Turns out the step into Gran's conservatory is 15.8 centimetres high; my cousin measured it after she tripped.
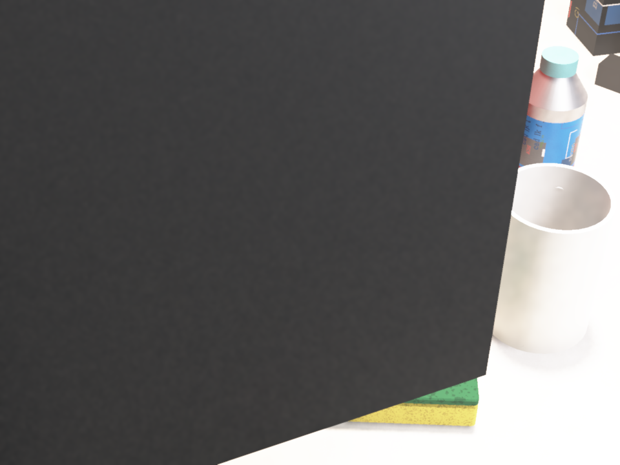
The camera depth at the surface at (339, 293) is 50.7 centimetres.
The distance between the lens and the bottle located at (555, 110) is 82.5 centimetres.
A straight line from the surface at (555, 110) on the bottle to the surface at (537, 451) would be 29.7 centimetres long.
